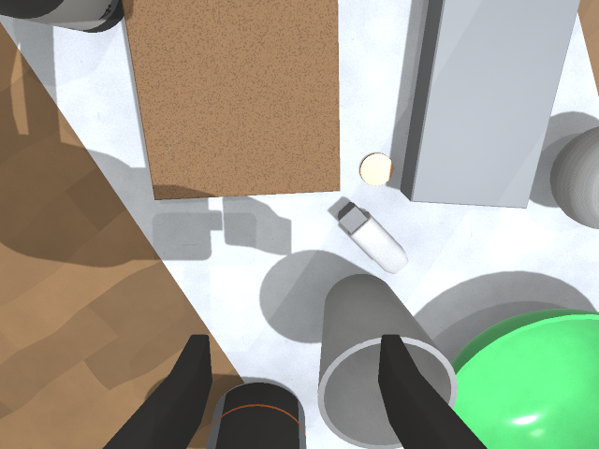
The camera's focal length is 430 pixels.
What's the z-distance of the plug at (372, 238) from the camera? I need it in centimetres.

The camera sees the plug at (372, 238) at a depth of 24.9cm.

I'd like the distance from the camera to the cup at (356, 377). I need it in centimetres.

The depth of the cup at (356, 377) is 25.2cm.

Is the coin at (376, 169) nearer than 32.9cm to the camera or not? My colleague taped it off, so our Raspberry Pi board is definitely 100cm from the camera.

yes

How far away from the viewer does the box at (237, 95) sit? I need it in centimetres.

The camera sees the box at (237, 95) at a depth of 20.9cm.

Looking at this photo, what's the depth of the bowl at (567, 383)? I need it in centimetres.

The bowl at (567, 383) has a depth from the camera of 30.4cm.

